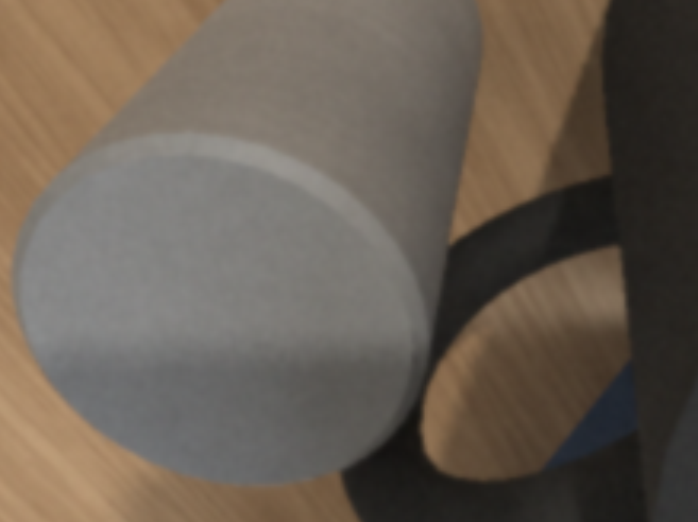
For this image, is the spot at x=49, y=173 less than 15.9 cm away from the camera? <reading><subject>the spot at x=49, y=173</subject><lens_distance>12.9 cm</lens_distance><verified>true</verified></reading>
Yep.
